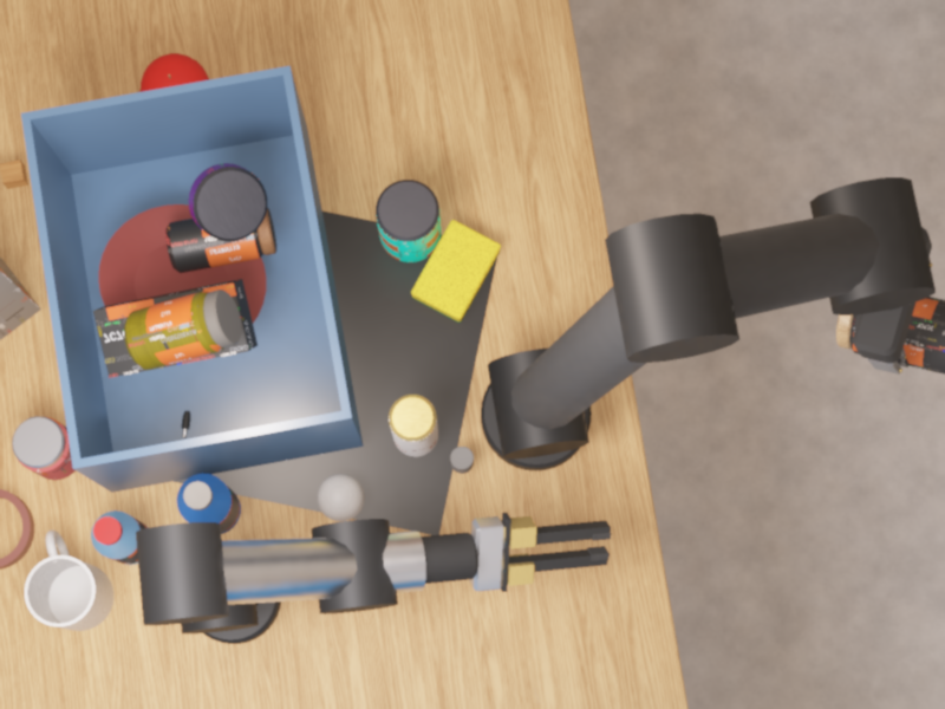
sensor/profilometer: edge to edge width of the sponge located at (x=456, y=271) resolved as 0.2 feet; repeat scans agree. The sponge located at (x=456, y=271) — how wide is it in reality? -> 0.2 feet
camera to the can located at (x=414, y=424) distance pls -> about 6.3 feet
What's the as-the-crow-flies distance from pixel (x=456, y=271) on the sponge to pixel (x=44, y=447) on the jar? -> about 1.5 feet
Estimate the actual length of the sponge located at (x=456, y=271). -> about 0.3 feet
